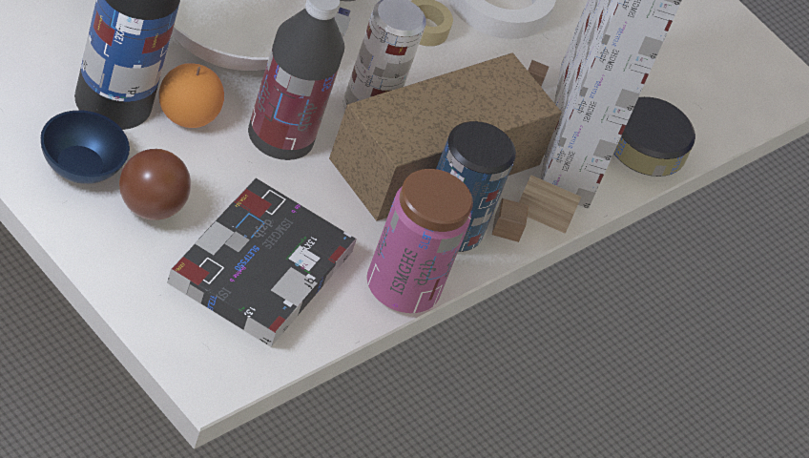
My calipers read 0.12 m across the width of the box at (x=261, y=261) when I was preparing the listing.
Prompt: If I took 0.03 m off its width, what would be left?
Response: 0.09 m

